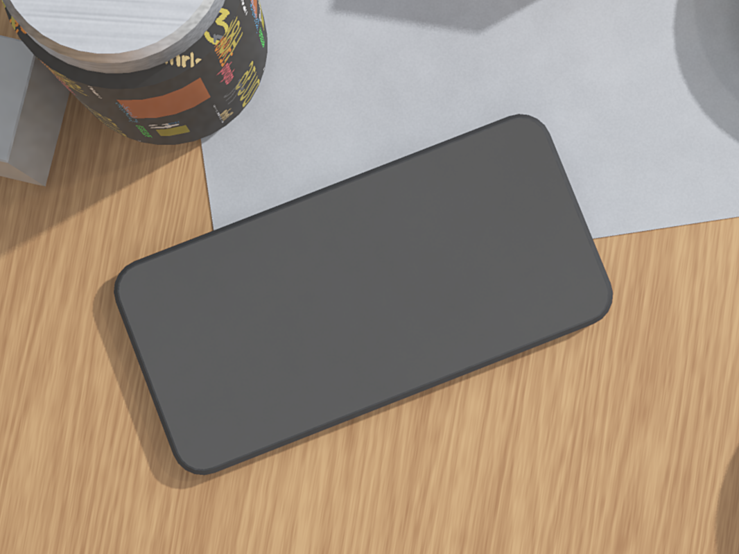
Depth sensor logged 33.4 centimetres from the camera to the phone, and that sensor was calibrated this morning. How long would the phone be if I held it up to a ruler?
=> The overall length of the phone works out to 11.6 centimetres.
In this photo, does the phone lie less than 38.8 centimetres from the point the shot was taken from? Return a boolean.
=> True
